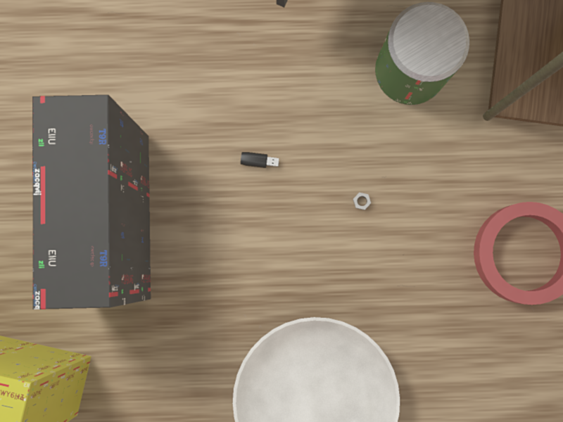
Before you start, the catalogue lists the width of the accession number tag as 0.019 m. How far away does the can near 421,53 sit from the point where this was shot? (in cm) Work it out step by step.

True span ≈ 7.1 cm
Edges: (386, 36), (456, 71)
Span in pixels = √((456 − 386)² + (71 − 36)²) = 78 px
Focal length ≈ 800 px
Distance from the camera = focal length × true span ÷ span in pixels = 800 × 7.1 ÷ 78 = 72.8 cm
